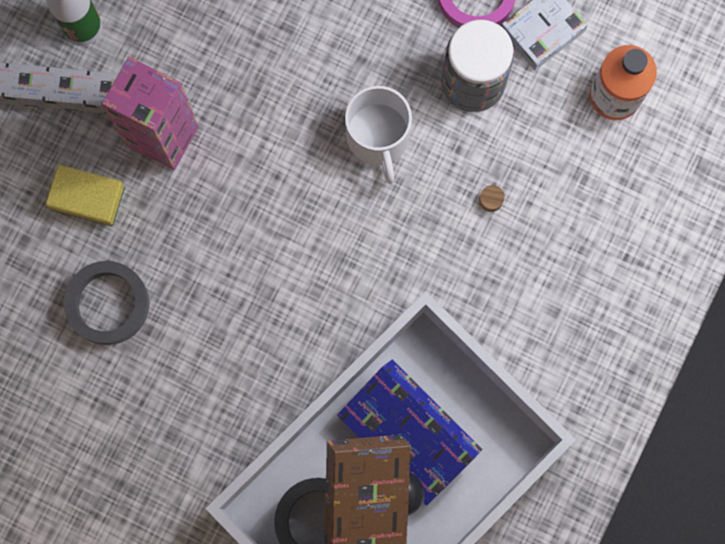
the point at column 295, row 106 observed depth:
1.99 metres
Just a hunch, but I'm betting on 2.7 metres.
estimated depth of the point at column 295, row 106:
1.99 metres
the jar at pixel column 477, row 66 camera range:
1.86 metres
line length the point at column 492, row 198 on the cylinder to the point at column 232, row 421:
0.44 metres
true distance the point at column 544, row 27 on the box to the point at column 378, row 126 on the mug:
0.25 metres
